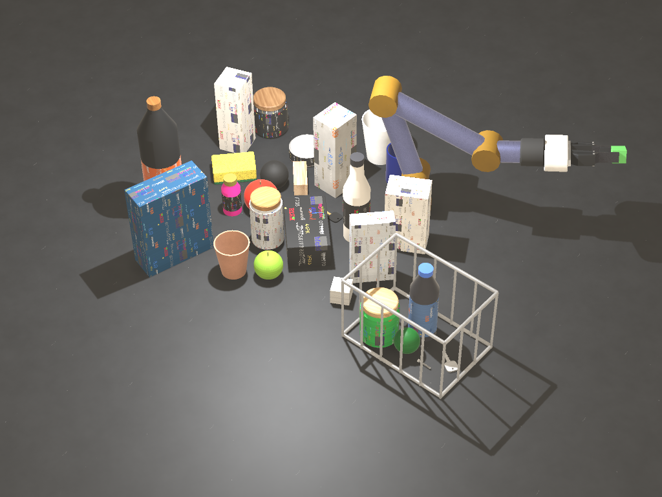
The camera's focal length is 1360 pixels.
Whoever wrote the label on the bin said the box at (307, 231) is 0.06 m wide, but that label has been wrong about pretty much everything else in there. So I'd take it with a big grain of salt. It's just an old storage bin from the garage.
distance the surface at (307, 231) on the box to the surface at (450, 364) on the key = 0.45 m
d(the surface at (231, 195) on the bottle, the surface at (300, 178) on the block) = 0.18 m
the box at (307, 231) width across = 0.09 m
